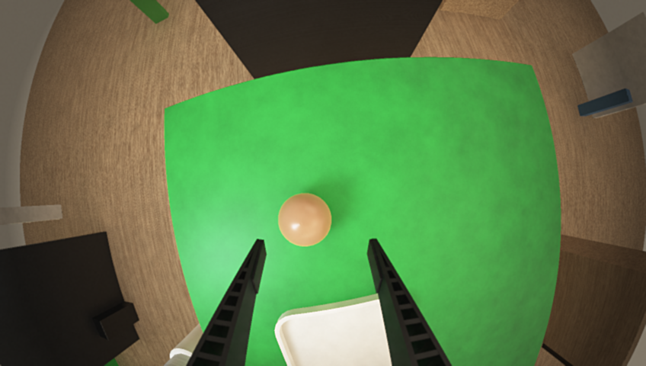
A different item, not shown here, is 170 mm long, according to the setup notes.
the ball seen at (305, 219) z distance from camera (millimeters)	217
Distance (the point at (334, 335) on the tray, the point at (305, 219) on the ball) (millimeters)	179
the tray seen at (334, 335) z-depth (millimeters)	266
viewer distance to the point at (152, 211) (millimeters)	1075
